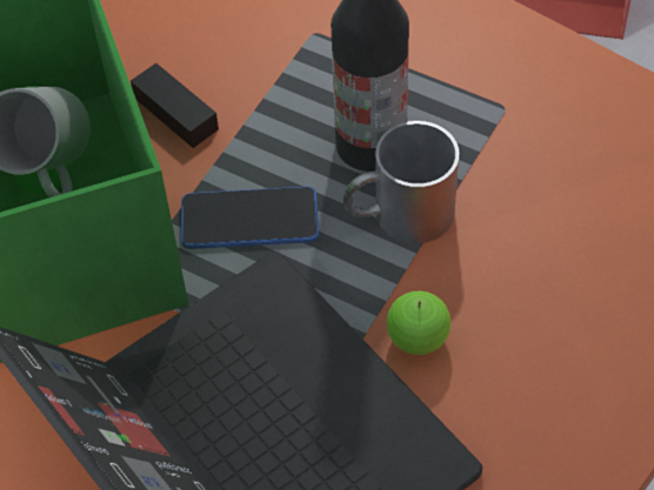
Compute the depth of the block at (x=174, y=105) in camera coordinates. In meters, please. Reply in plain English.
Roughly 1.56 meters from the viewpoint.

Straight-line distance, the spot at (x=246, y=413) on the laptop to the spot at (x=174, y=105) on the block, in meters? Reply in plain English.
It comes to 0.38 meters.

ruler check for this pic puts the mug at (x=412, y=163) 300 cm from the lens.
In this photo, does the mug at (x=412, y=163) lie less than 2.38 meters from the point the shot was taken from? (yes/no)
No

